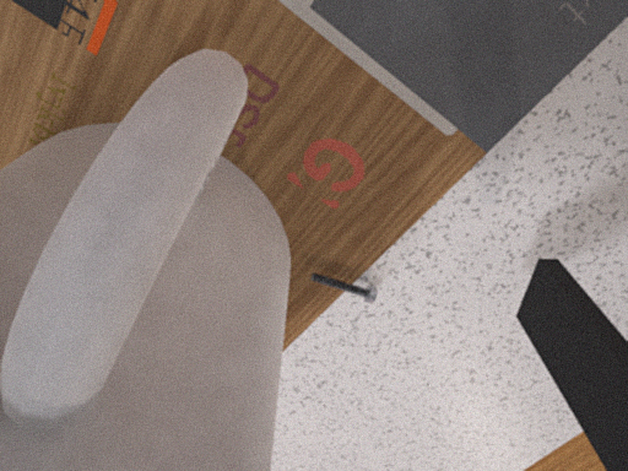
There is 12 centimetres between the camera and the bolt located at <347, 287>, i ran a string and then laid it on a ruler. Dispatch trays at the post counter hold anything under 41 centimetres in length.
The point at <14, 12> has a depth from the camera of 8 centimetres.
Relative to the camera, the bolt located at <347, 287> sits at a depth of 12 centimetres.
